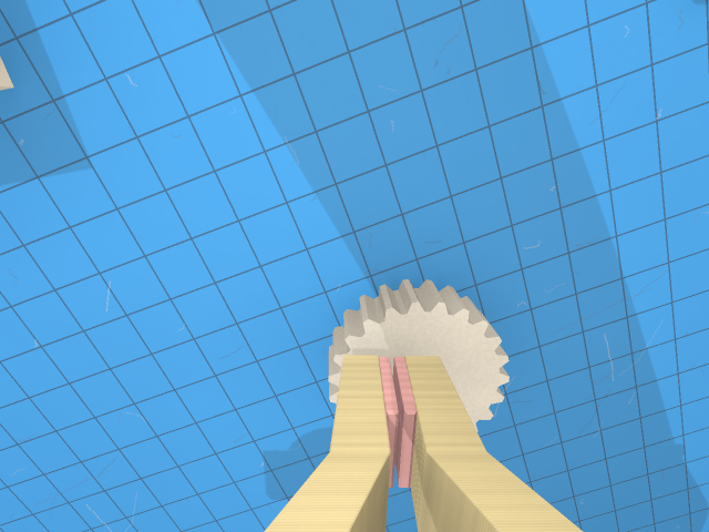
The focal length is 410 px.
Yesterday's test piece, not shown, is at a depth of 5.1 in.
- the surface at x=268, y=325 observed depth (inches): 4.1
